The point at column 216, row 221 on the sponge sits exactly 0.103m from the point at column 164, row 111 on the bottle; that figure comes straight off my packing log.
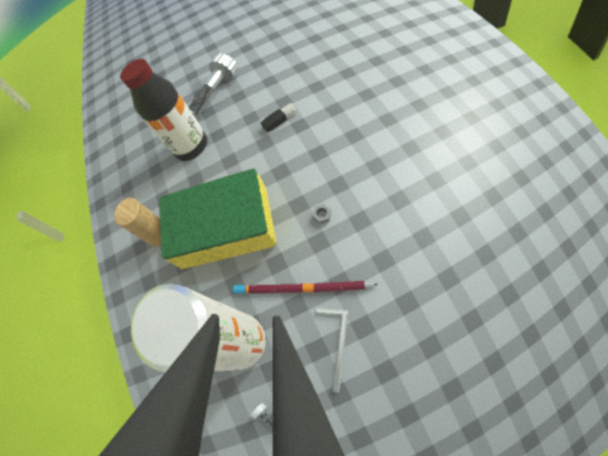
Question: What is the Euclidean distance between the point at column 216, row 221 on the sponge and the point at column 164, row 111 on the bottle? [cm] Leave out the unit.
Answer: 10.3

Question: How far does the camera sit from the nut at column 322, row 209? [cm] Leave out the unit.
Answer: 27.6

